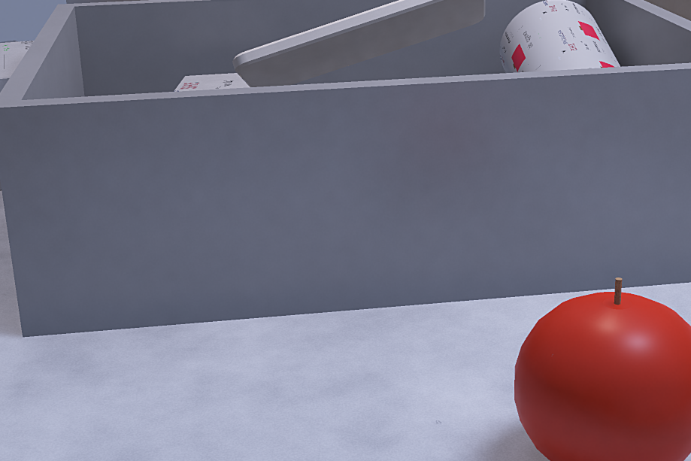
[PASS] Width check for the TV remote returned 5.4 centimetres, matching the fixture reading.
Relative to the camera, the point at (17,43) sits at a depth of 90.3 centimetres.
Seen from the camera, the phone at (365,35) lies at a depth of 66.1 centimetres.
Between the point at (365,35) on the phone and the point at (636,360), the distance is 30.7 centimetres.
